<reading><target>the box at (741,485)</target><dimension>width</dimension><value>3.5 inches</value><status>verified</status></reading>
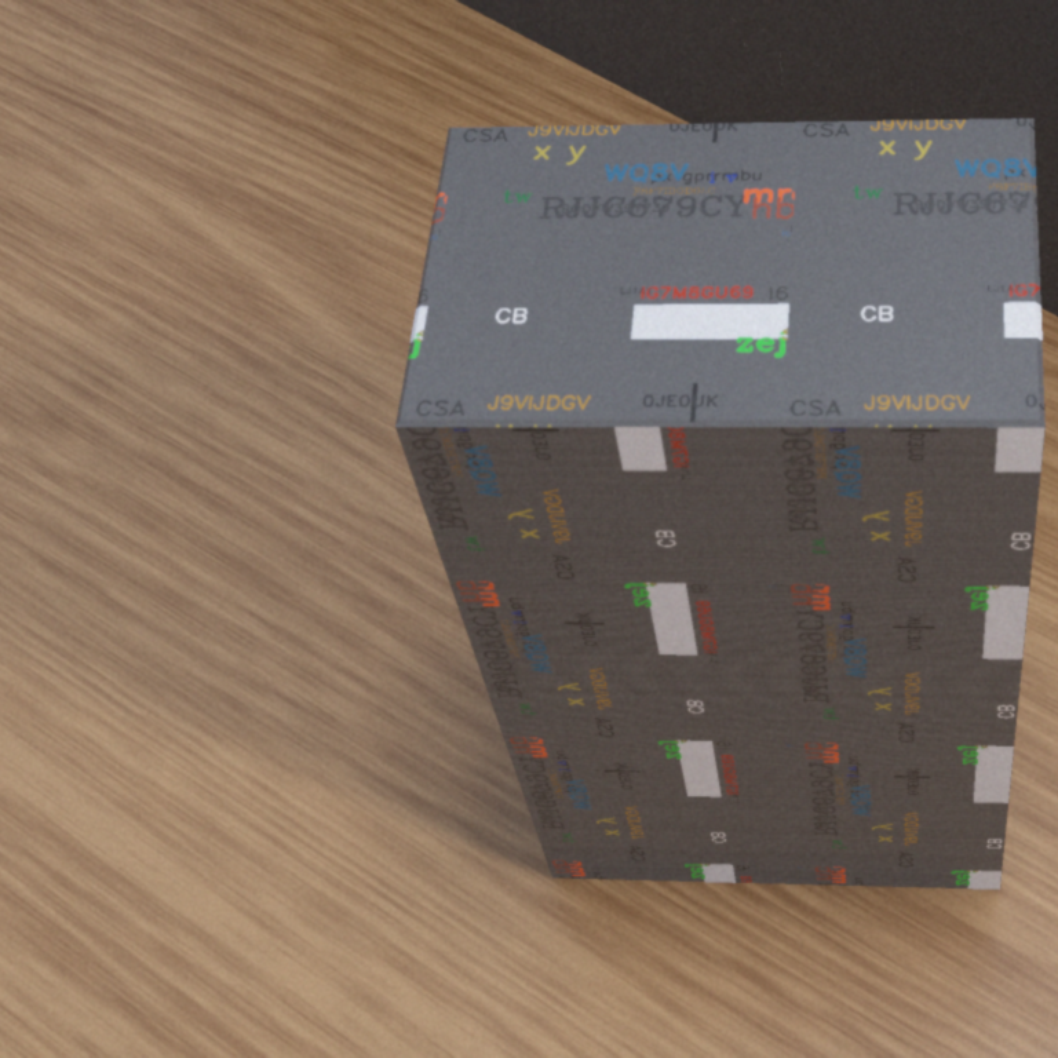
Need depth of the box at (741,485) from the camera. 11.4 inches
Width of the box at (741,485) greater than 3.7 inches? no
